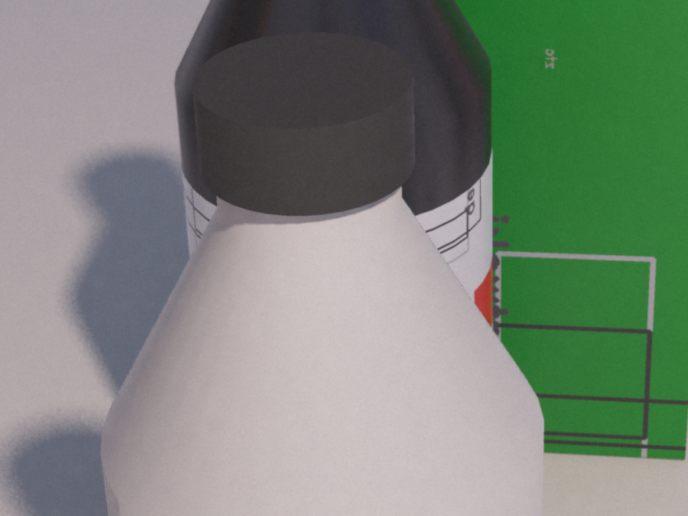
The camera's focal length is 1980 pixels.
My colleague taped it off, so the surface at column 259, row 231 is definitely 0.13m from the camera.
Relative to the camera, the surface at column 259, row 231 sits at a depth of 0.13m.
